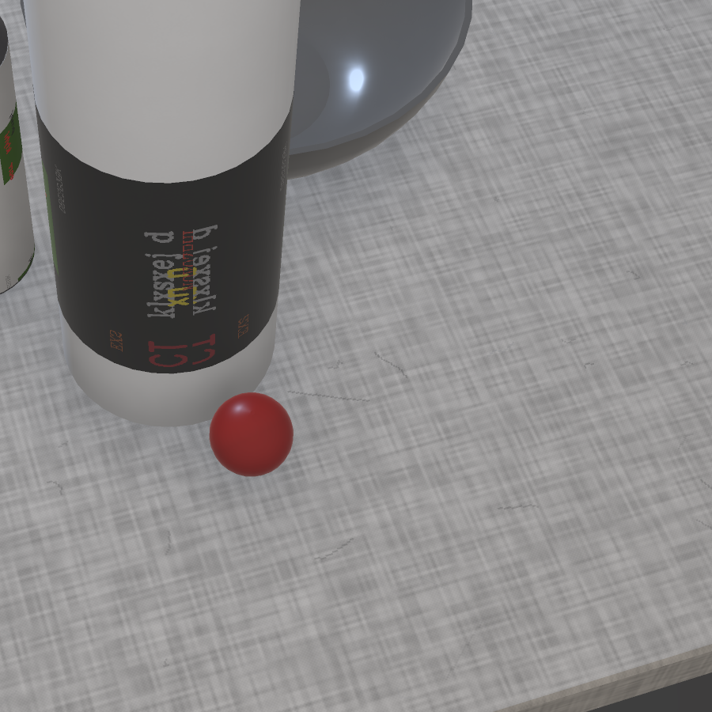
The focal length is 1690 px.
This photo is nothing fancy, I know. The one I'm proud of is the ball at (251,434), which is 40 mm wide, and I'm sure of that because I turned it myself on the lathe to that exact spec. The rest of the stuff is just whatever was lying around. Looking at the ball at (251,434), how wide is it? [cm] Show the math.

True size ≈ 4.0 cm (given)
There's nothing to calculate: the width is 4.0 cm.
